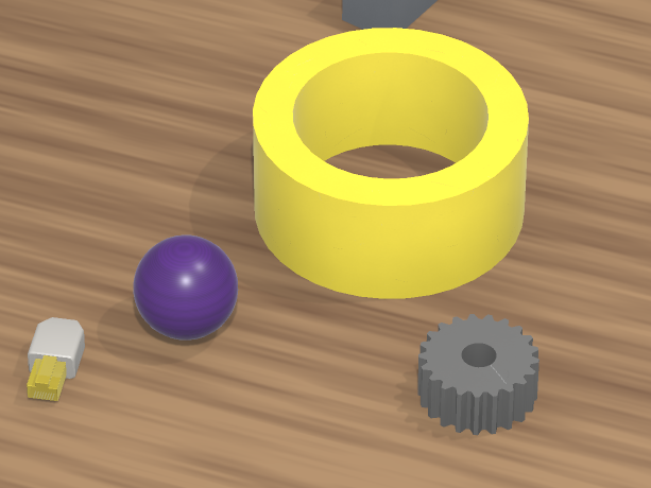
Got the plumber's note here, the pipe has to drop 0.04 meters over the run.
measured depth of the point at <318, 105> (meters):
1.52
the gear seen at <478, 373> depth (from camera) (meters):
1.42
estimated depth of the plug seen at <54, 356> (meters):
1.44
